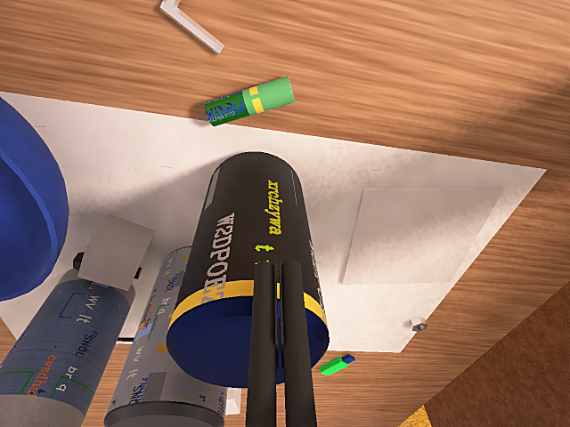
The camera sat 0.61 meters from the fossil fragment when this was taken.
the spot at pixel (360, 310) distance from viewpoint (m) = 0.314
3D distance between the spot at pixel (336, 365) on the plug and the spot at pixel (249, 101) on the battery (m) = 0.341
